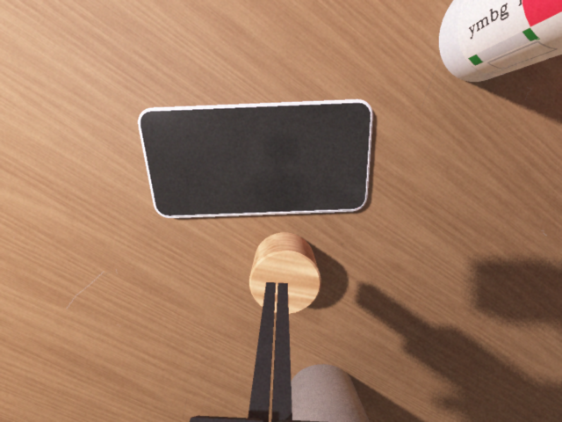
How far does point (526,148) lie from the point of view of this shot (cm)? 15.4 centimetres
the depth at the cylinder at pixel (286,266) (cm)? 13.9 centimetres
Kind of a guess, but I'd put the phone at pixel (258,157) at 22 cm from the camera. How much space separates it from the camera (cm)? 14.7 centimetres
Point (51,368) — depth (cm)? 20.4 centimetres
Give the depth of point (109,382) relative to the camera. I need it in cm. 20.9 centimetres
